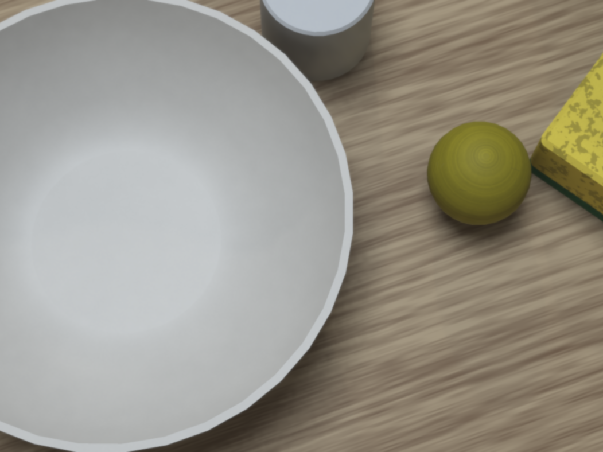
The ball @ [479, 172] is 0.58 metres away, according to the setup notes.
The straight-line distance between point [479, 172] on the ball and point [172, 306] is 0.154 metres.
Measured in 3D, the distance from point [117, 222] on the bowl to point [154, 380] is 0.08 metres.
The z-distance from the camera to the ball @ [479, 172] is 0.58 metres.
